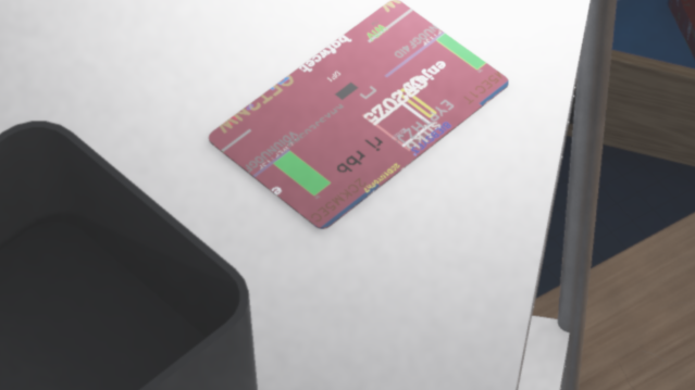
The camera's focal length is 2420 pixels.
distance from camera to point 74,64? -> Approximately 79.2 cm.
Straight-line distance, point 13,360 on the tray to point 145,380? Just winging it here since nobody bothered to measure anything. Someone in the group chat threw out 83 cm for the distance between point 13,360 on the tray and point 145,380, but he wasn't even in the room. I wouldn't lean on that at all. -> approx 4 cm
